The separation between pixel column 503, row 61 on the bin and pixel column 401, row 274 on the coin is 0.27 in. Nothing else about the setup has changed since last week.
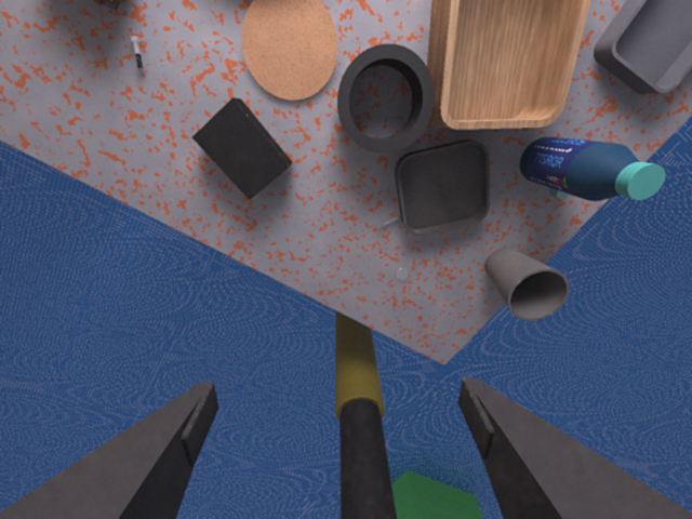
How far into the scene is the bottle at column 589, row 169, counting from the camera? 11.4 in
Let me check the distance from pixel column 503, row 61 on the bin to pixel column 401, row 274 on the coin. Roughly 11.1 in. The 0.27 in figure must have the wrong number or unit.
